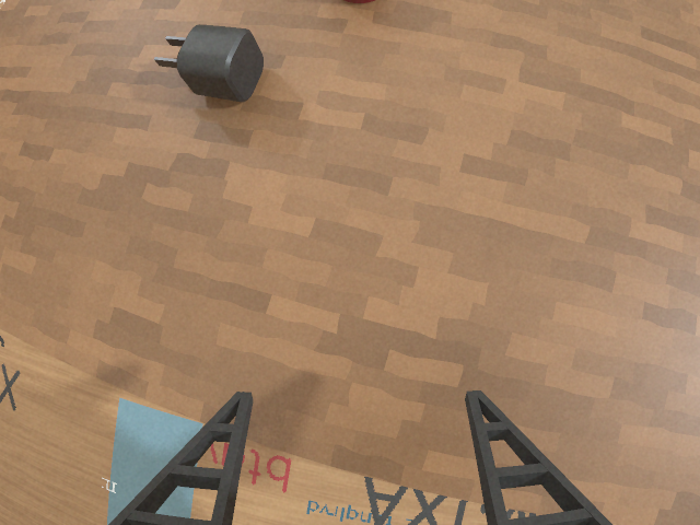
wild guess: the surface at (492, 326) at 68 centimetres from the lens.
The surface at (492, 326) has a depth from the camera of 18.3 centimetres.
